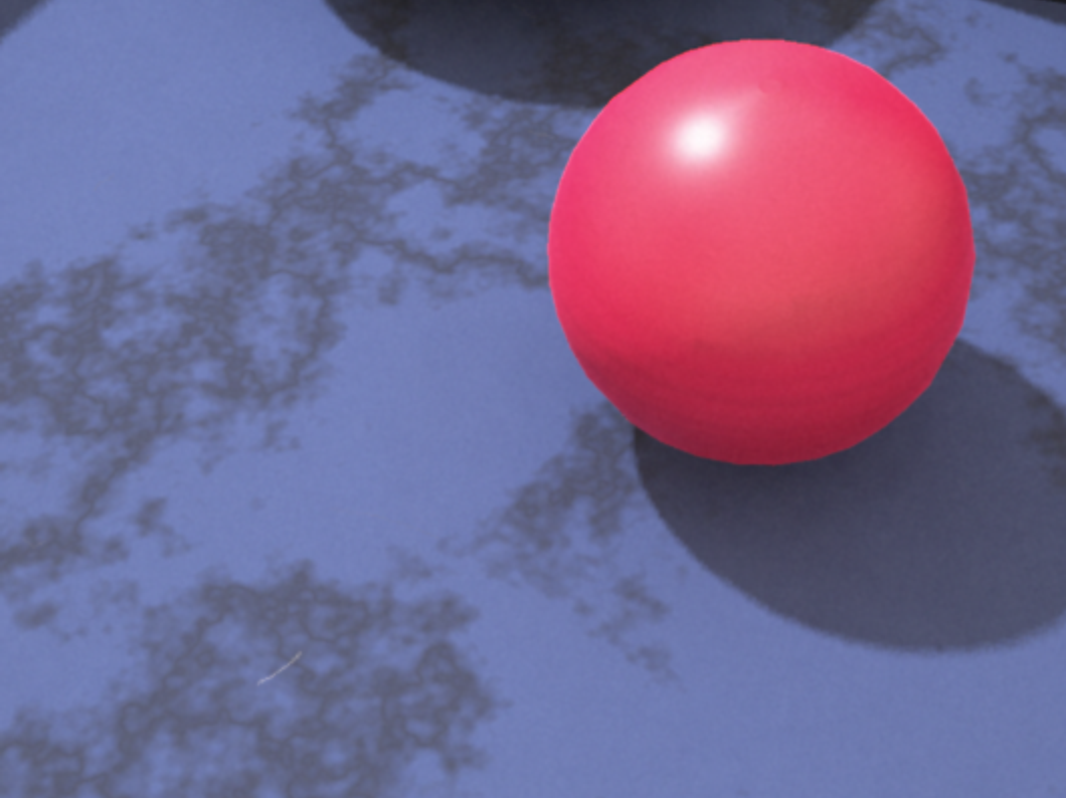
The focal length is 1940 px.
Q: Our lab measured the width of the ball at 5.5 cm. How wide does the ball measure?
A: 5.5 cm
